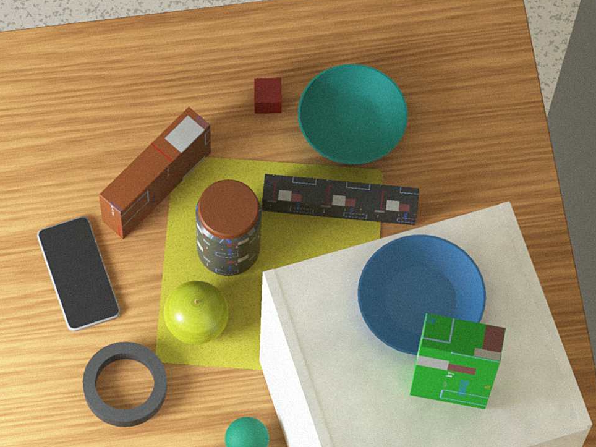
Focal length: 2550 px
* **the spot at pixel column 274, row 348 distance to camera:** 3.1 m
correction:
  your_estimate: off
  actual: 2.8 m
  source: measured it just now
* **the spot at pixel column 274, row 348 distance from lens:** 2.8 m
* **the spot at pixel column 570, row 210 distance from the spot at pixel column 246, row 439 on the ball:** 0.8 m
